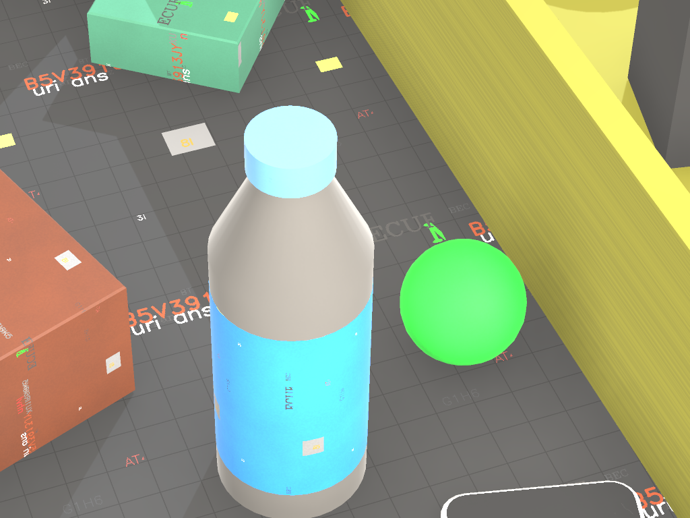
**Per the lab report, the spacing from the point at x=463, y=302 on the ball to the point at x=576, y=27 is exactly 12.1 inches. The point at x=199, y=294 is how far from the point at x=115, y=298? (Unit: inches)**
4.5 inches

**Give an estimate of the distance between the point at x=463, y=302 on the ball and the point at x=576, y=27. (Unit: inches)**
12.1 inches

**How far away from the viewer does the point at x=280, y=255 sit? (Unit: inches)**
37.1 inches

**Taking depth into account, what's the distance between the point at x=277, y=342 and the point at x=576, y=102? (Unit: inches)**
8 inches

